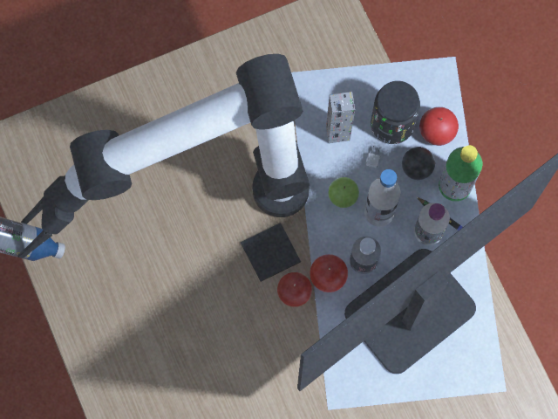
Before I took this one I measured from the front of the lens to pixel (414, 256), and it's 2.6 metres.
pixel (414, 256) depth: 2.6 metres
